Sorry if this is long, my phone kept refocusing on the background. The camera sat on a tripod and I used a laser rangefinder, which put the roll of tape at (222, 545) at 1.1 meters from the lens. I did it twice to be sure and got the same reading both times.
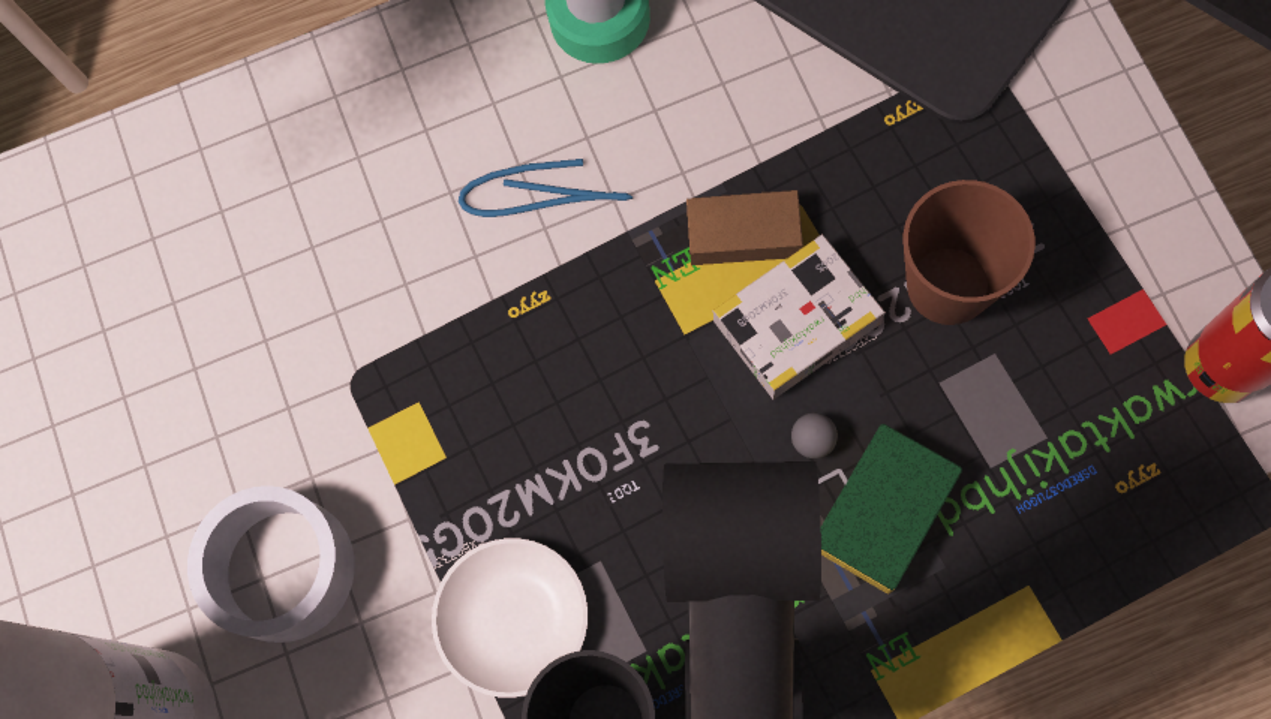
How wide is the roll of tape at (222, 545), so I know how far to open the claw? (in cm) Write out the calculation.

Distance from the camera = 110.0 cm (from the question)
Edges: (194, 539), (349, 590)
Size in pixels = √((349 − 194)² + (590 − 539)²) = 163 px
Focal length ≈ 1420 px
Actual size = distance from the camera × size in pixels / focal length = 110.0 × 163 / 1420 = 12.6 cm
